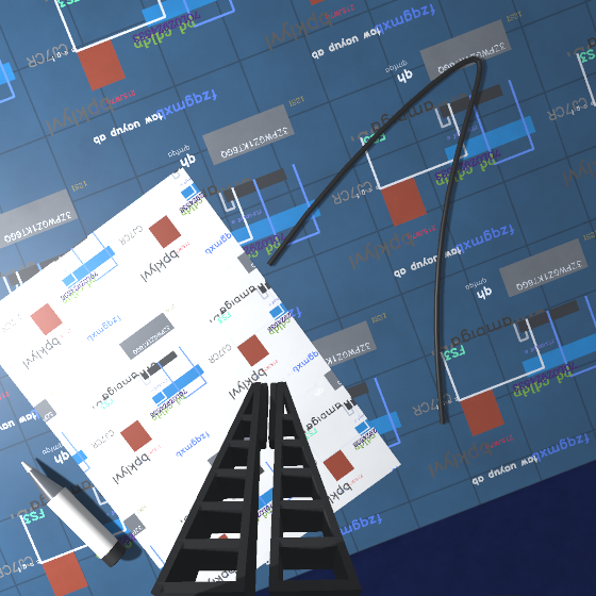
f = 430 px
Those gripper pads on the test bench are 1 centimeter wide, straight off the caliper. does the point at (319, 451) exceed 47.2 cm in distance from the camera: no
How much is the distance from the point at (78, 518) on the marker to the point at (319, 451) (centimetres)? 19.5 cm
